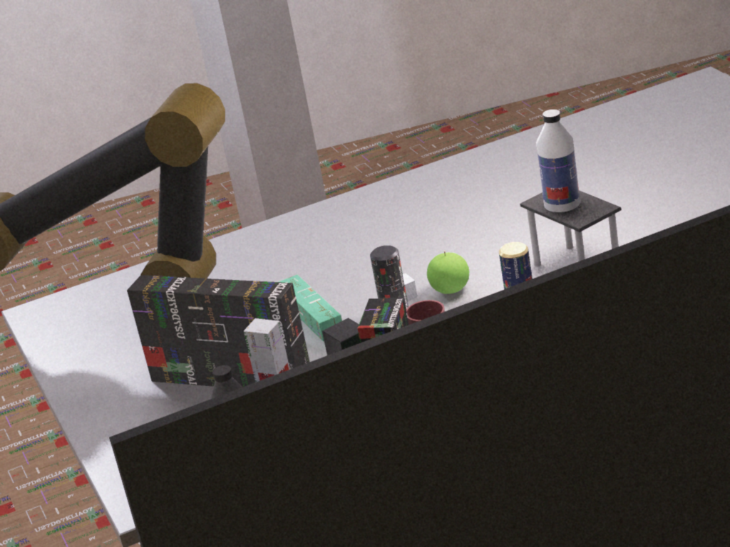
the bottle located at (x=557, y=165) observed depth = 3 meters.
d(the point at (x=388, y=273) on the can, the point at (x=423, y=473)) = 0.7 meters.
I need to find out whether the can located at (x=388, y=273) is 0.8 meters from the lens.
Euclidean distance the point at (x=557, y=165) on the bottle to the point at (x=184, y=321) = 0.7 meters.
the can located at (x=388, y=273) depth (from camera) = 3 meters.
